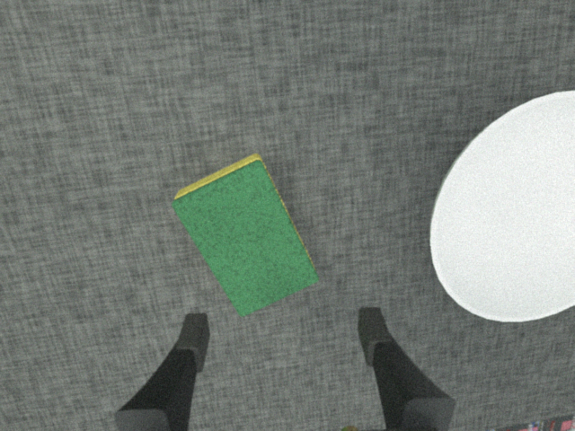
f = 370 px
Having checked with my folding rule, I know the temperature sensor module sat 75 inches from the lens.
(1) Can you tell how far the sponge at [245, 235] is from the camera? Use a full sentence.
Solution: The sponge at [245, 235] is at a depth of 8.4 inches.
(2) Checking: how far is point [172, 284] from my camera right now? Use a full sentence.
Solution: Along the camera's viewing axis, point [172, 284] is 9.7 inches out.
